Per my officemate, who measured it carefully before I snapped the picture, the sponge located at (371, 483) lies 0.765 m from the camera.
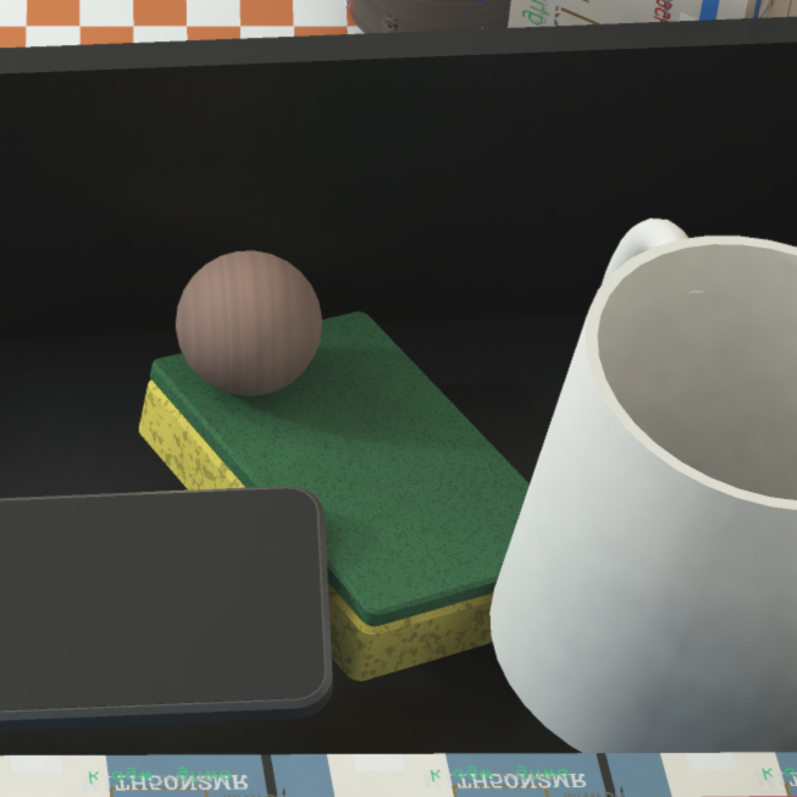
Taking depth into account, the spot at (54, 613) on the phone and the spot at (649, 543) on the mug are 0.126 m apart.
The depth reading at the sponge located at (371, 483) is 0.765 m.
